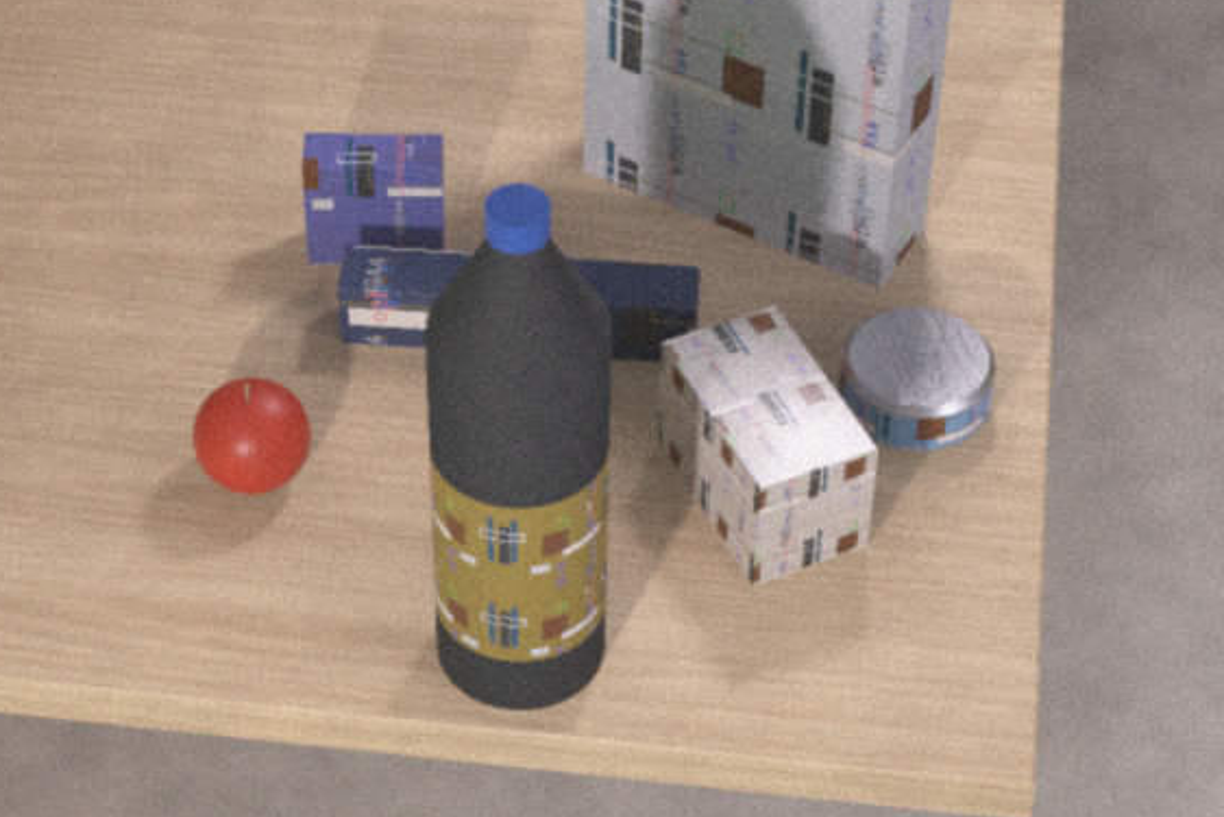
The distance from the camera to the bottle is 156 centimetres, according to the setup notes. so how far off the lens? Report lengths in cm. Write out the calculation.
Depth ≈ 156.0 cm (your figure)
No estimate is needed, so the answer is 156.0 cm.
